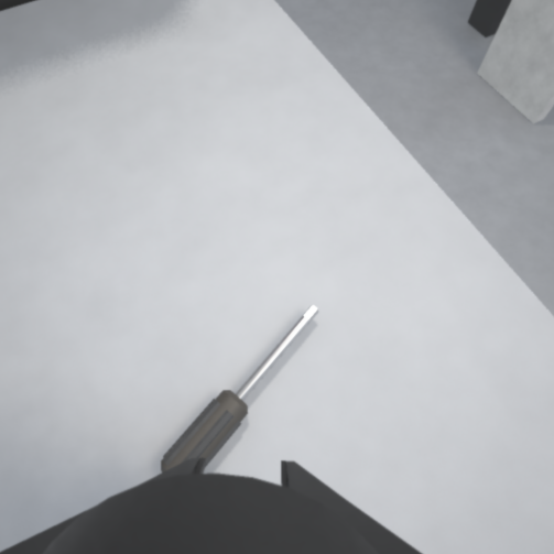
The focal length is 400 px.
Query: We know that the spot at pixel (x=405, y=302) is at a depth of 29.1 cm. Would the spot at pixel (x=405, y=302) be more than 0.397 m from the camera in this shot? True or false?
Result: False
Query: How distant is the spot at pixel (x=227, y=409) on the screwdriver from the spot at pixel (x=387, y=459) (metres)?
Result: 0.103 m
